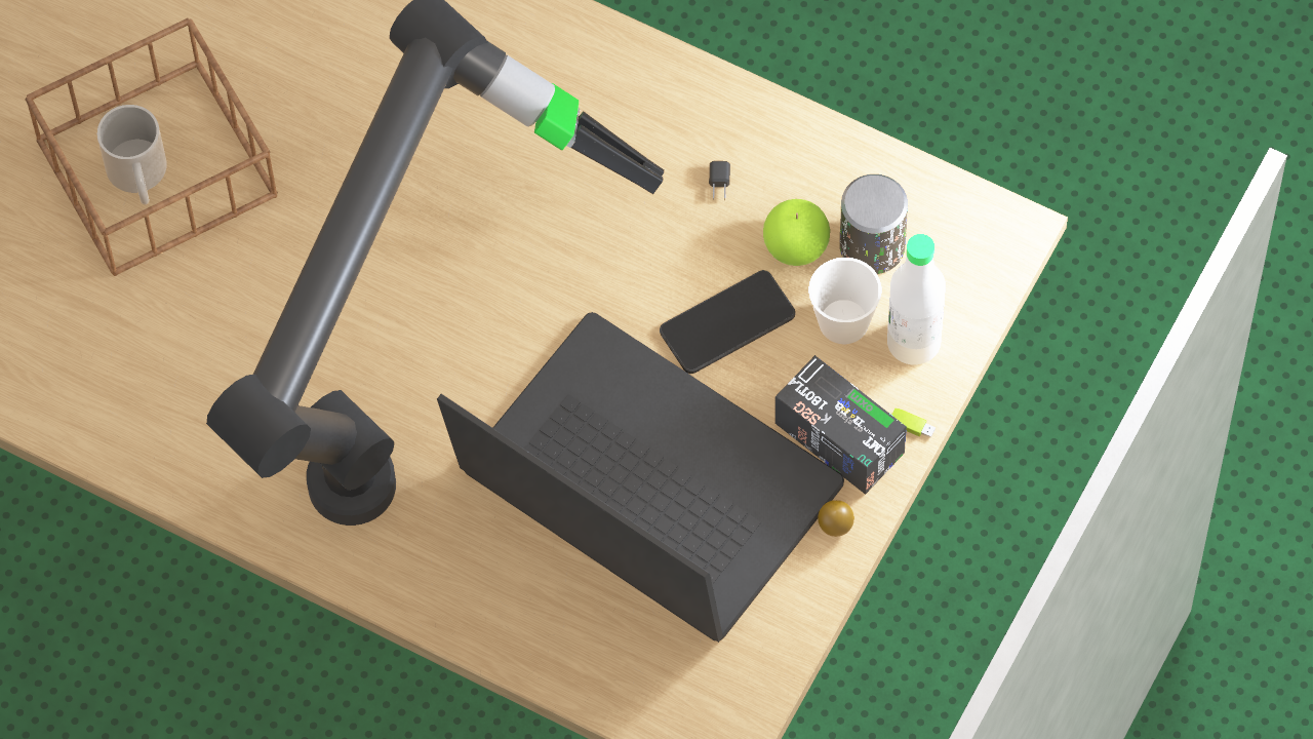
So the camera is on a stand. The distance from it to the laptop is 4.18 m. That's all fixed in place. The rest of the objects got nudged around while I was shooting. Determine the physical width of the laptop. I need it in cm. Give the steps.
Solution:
Depth = 418.0 cm (from the question)
Endpoints: (525, 388), (782, 561)
Apparent size = √((782 - 525)² + (561 - 388)²) = 310 px
Focal length ≈ 4920 px
Real size = depth × apparent size / focal length = 418.0 × 310 / 4920 = 26.3 cm
